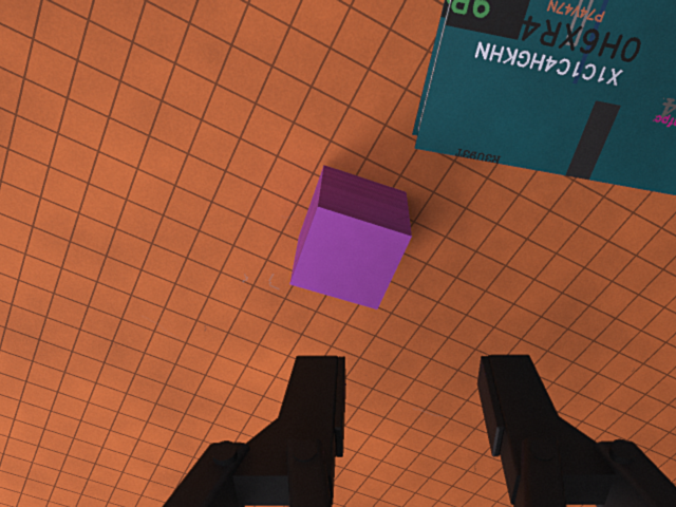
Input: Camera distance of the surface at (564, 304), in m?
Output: 0.23 metres from the camera.
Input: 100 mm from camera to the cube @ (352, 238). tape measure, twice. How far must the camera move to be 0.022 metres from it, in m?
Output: That comes to 0.078 metres.
